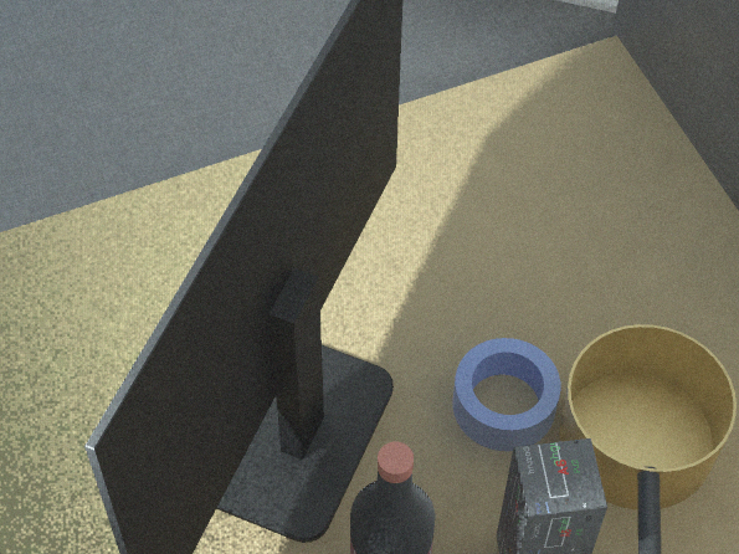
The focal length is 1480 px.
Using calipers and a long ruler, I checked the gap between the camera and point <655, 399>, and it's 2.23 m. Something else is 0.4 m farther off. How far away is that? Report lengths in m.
2.63
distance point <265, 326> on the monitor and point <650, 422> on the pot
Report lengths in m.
0.67
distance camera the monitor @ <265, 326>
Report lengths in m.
1.86
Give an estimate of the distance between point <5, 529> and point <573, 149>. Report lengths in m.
1.11
